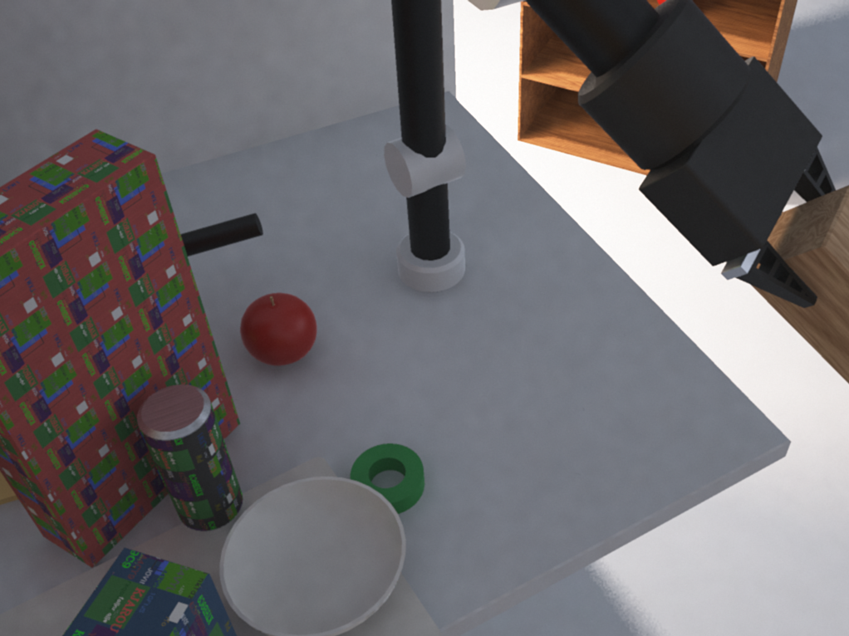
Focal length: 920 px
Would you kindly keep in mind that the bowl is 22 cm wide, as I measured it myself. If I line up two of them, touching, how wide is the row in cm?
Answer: 44
